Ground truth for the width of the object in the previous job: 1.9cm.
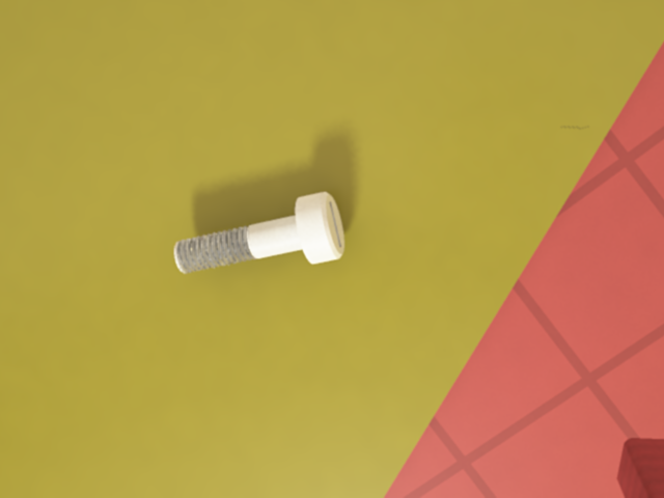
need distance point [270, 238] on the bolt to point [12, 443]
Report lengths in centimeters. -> 11.8 centimetres
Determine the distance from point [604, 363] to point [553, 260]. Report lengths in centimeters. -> 3.3 centimetres
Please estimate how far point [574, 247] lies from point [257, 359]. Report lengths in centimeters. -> 9.9 centimetres
